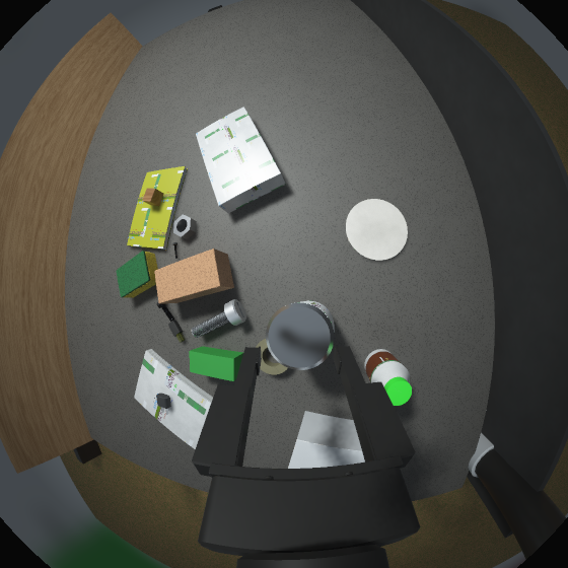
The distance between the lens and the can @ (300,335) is 233 millimetres.
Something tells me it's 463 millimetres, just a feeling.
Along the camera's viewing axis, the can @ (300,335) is 233 millimetres out.
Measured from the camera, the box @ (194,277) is 331 millimetres away.
